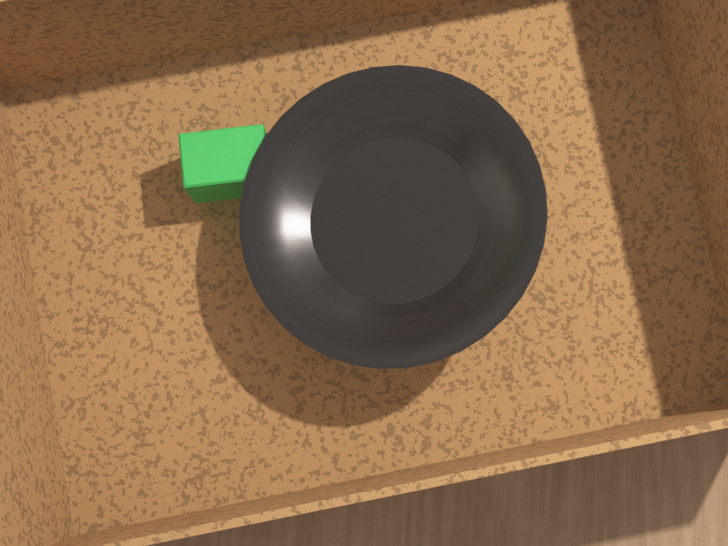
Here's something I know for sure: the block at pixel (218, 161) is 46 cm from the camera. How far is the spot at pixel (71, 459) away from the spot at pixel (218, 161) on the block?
14.6 cm

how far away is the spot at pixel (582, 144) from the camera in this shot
49.5 cm

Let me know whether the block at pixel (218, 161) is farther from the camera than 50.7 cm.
no

